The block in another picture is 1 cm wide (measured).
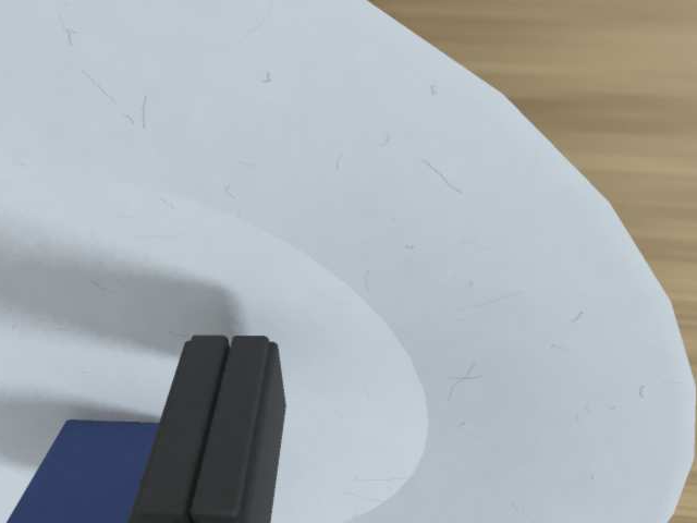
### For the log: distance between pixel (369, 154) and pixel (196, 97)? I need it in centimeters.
About 2.6 cm, straight-line.

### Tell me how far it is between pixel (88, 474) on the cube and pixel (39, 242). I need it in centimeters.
I get 6.2 cm.

